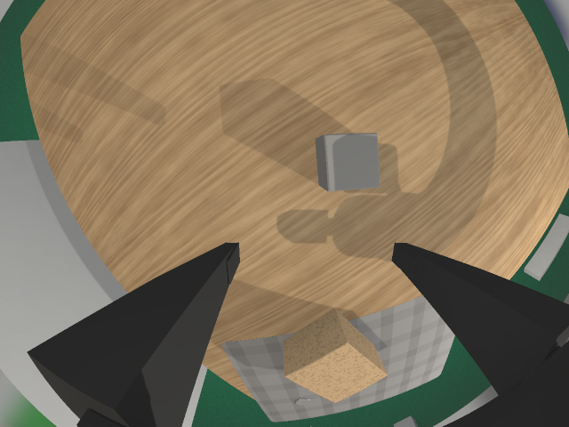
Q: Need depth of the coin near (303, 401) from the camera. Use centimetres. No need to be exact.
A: Approx. 29 cm.
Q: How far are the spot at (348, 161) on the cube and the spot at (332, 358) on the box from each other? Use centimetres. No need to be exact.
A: Approx. 18 cm.
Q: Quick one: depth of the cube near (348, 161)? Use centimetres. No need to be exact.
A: Approx. 16 cm.
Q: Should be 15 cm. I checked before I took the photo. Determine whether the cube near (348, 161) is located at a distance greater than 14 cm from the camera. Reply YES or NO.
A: YES.
